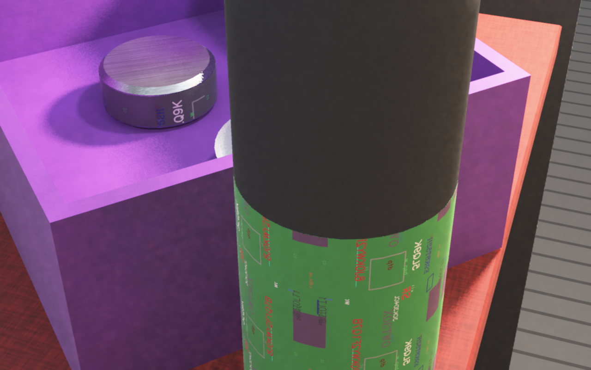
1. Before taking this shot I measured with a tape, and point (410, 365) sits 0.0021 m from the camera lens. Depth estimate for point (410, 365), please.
It looks closer to 0.381 m, so I'd double-check that 0.0021 m.
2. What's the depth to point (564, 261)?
1.784 m.
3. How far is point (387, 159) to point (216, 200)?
0.14 m.
